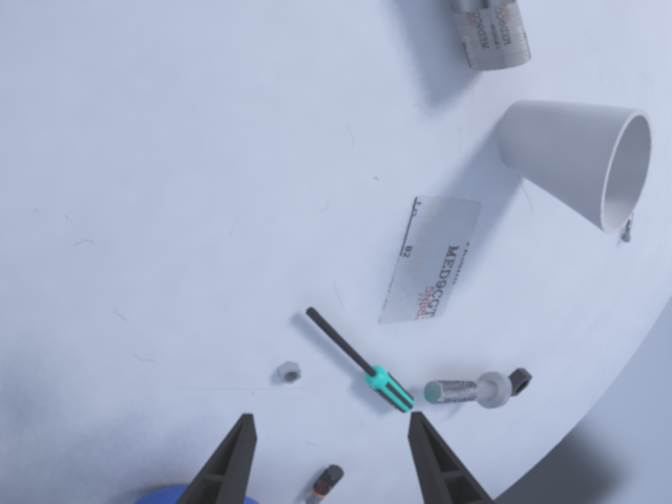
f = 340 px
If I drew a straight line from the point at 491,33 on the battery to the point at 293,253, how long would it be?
5.5 in
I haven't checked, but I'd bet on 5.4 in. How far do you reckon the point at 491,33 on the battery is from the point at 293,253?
5.5 in
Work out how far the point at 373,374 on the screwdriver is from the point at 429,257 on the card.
3.4 in
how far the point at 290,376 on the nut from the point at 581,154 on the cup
7.9 in
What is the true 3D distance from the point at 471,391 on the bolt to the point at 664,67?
17.4 in
